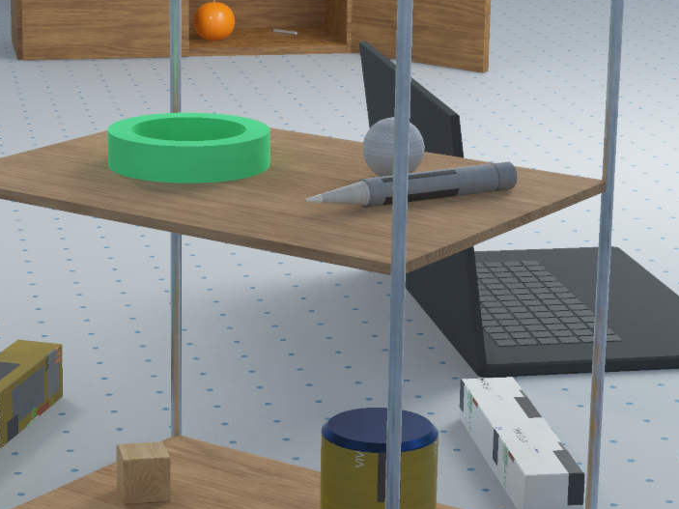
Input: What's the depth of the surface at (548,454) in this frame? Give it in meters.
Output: 1.5 meters
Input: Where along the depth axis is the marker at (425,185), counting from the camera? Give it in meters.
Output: 1.3 meters
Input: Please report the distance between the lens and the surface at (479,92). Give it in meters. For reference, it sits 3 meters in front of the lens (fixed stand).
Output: 3 meters
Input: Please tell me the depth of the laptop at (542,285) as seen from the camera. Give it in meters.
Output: 2 meters
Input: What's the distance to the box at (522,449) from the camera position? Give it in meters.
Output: 1.5 meters
